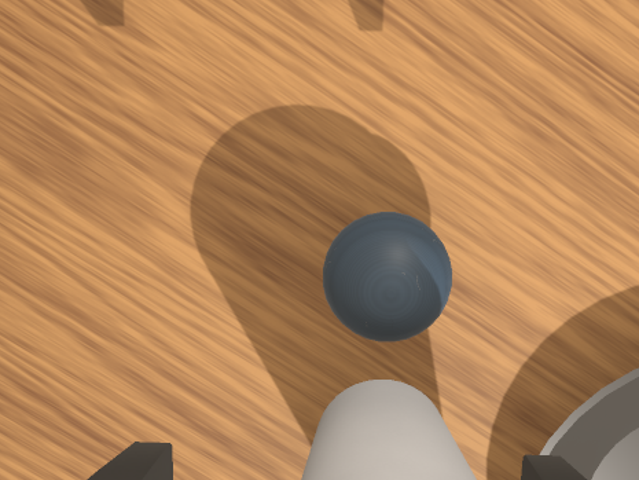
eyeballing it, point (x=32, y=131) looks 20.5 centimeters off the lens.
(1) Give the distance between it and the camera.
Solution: approx. 25.1 centimeters
